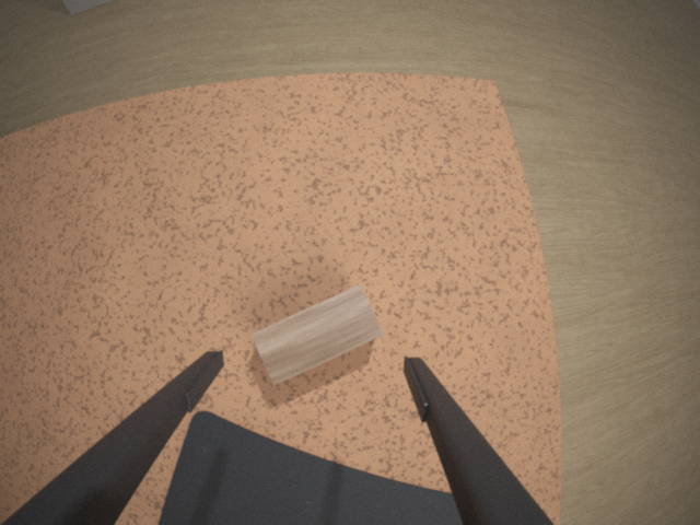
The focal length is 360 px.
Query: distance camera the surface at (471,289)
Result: 26.9 centimeters.
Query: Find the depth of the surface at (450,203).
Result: 28.3 centimeters.
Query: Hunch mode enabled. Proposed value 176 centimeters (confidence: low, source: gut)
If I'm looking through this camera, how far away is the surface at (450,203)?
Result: 28.3 centimeters.
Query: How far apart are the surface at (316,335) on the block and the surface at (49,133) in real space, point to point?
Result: 35.1 centimeters.
